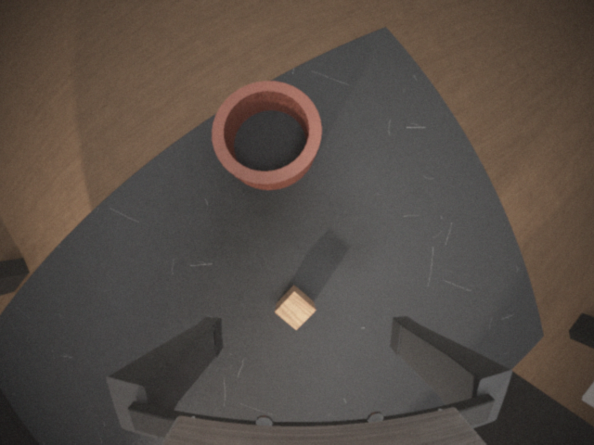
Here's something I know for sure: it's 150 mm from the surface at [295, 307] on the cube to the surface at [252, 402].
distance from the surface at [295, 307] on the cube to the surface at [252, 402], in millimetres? 150 mm
